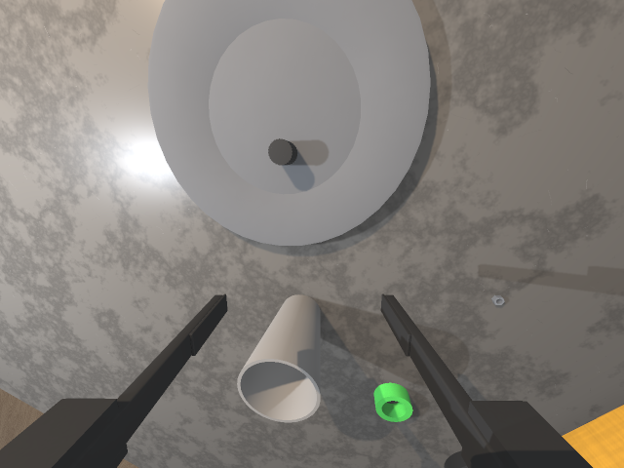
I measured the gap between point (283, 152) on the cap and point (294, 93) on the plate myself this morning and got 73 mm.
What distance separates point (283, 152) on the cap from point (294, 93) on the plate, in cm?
Going straight from point (283, 152) on the cap to point (294, 93) on the plate covers 7.3 centimeters.
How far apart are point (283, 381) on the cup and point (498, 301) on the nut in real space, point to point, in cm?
The segment joining point (283, 381) on the cup and point (498, 301) on the nut has a length of 30.7 centimeters.
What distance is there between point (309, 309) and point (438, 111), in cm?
Point (309, 309) and point (438, 111) are 29.1 centimeters apart.
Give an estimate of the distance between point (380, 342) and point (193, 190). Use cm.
Measured point to point, point (380, 342) and point (193, 190) are 35.8 centimeters apart.
